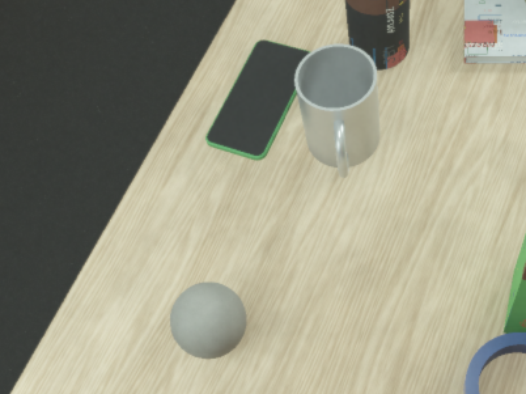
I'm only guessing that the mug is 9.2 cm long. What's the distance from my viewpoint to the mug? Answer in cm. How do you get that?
Actual span: about 12.8 cm
Endpoints: (334, 44), (340, 175)
Apparent span = sqrt((340 - 334)^2 + (175 - 44)^2) = 131 px
Focal length: about 780 px
Distance = focal length * actual span / apparent span = 780 * 12.8 / 131 = 76.2 cm
